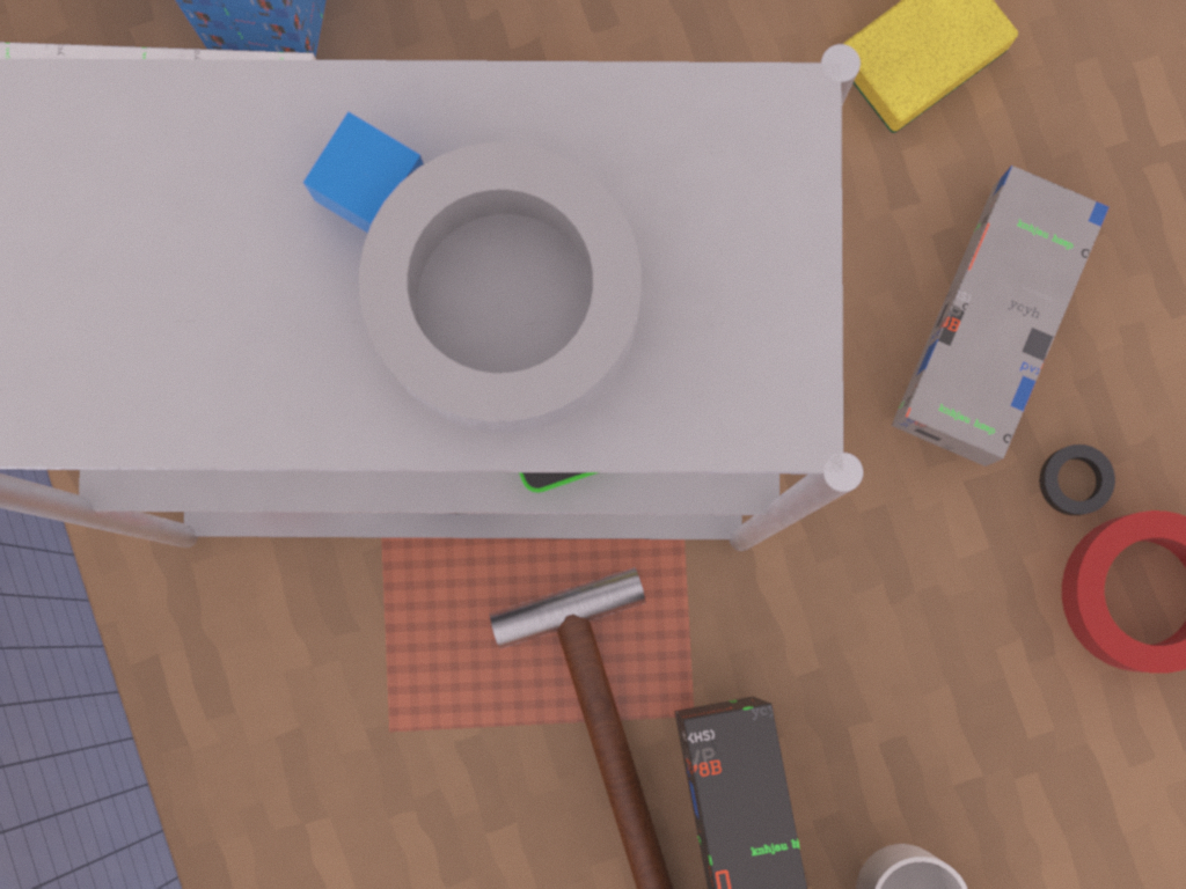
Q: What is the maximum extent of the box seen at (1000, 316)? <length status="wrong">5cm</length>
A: 20cm
